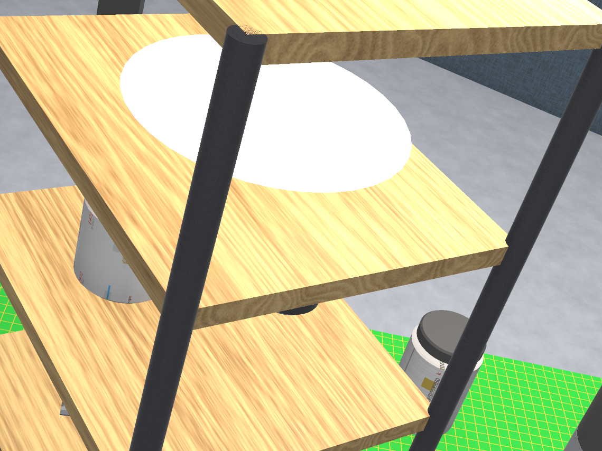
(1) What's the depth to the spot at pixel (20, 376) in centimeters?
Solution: It's about 99.1 centimetres away.
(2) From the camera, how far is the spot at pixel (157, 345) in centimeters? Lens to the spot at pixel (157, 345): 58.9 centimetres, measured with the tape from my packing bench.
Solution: The depth is 58.9 centimetres.
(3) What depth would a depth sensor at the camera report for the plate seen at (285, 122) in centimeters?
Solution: The depth is 78.4 centimetres.
